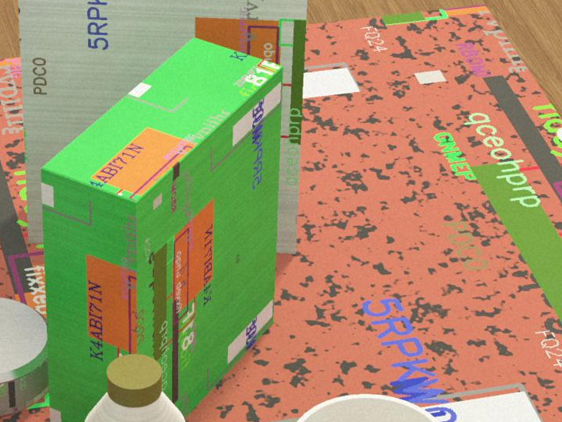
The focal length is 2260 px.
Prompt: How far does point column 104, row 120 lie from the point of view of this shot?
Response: 1.3 m

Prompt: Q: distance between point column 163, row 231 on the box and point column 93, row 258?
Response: 0.04 m

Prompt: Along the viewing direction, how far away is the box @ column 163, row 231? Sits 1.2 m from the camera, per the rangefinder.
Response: 1.2 m

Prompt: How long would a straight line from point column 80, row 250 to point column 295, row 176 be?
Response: 0.24 m

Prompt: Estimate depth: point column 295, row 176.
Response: 1.4 m

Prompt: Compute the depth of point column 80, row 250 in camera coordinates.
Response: 1.2 m

